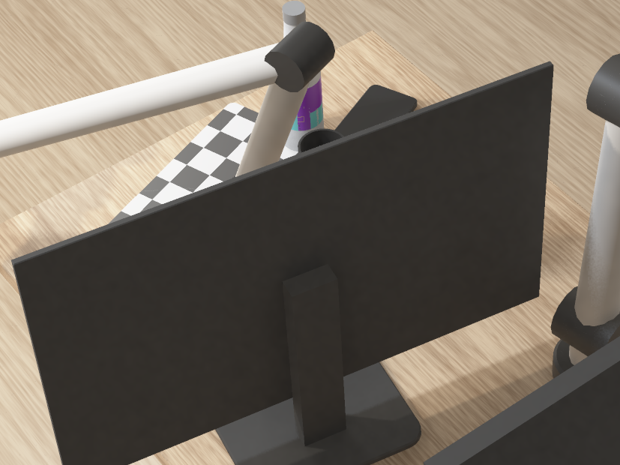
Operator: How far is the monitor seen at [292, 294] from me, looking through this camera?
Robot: 2 m
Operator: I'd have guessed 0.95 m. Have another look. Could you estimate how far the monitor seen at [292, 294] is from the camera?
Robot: 2 m
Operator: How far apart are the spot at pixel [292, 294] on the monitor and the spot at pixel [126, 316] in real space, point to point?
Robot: 0.18 m
